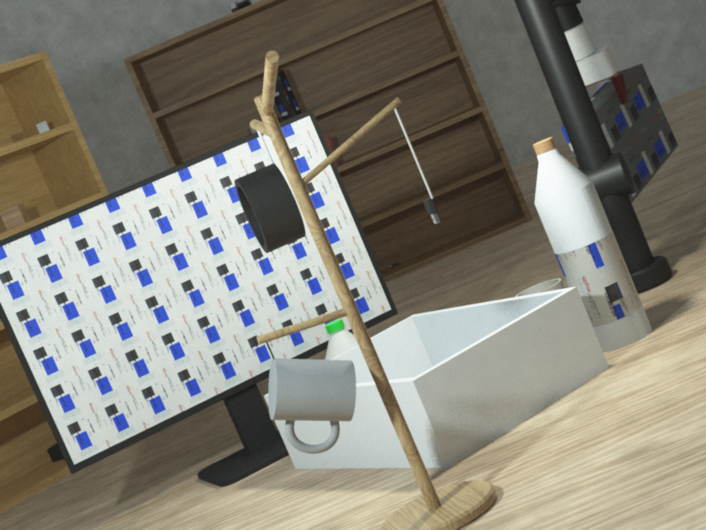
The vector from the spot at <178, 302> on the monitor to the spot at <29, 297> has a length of 0.2m.
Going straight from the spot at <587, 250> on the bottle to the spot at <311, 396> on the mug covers 0.6m.
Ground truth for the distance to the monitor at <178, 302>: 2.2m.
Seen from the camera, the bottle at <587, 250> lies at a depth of 1.9m.
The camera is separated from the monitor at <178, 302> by 2.2m.
